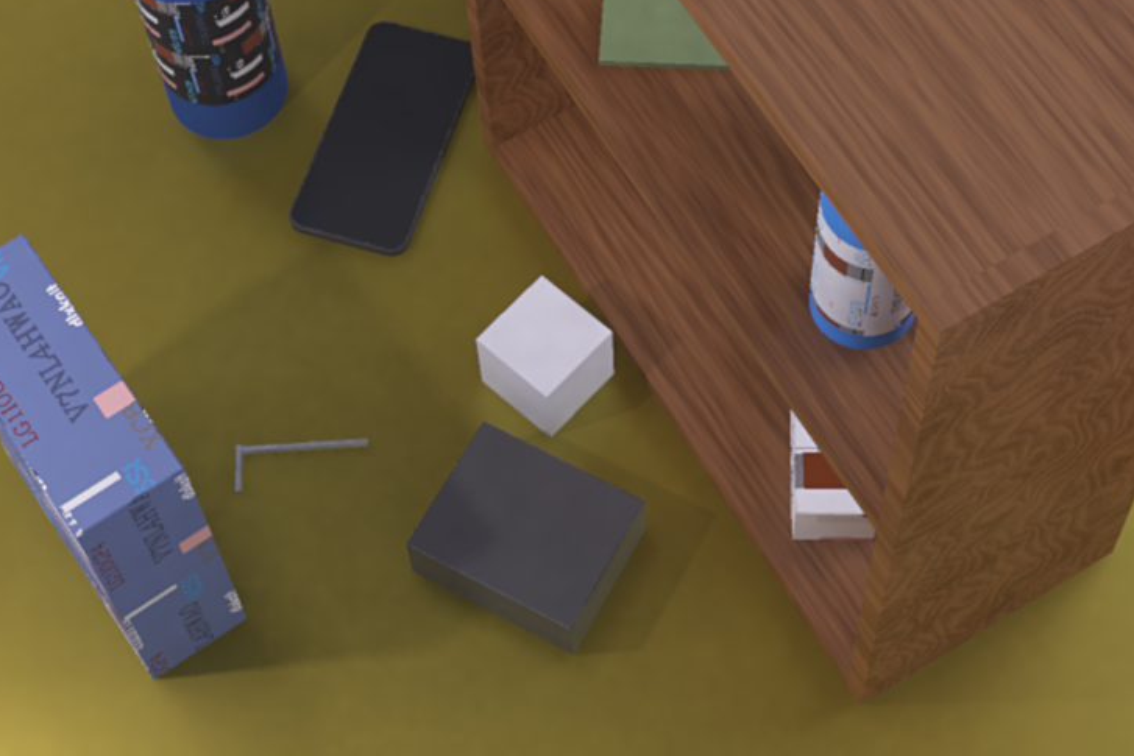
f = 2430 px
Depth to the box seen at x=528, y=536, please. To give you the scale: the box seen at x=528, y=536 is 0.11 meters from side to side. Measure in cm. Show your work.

True size ≈ 11.0 cm (given)
Opposite edges: (440, 490), (614, 581)
Size in the image = √((614 − 440)² + (581 − 490)²) = 196 px
Depth = focal length × true size / size in the image = 2430 × 11.0 / 196 = 136.4 cm
